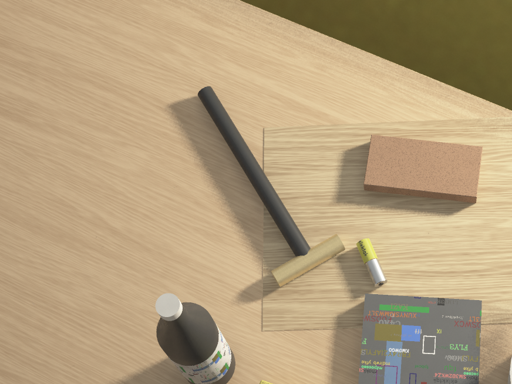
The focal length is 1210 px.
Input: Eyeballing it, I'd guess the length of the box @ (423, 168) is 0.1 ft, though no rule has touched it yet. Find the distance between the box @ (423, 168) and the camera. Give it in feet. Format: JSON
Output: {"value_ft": 5.9}
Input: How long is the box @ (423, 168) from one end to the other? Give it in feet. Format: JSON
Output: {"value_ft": 0.5}
